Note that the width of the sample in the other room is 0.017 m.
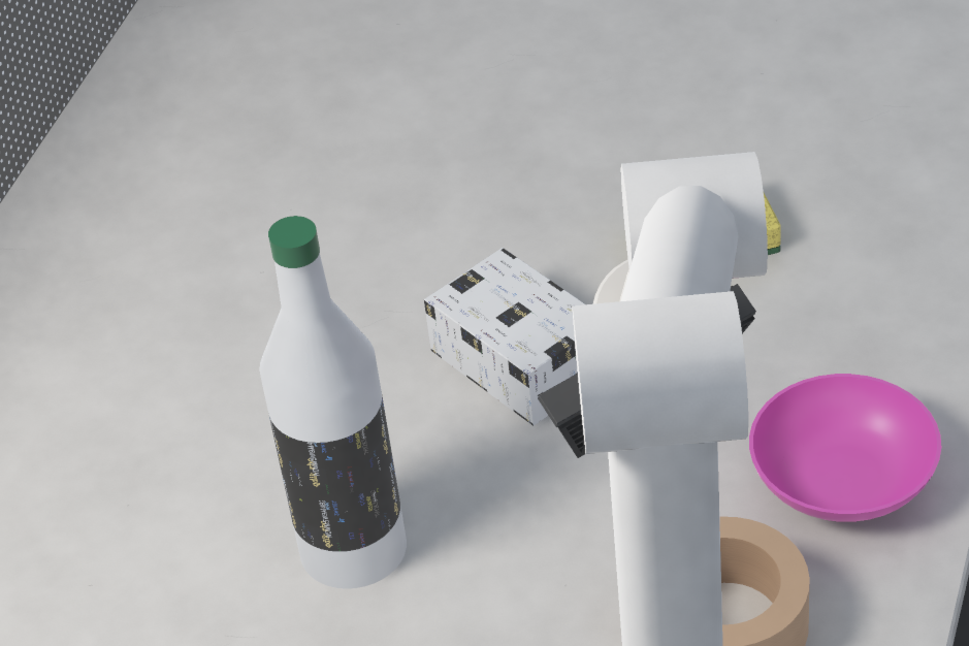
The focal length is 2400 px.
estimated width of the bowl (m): 0.14
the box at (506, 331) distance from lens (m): 1.77
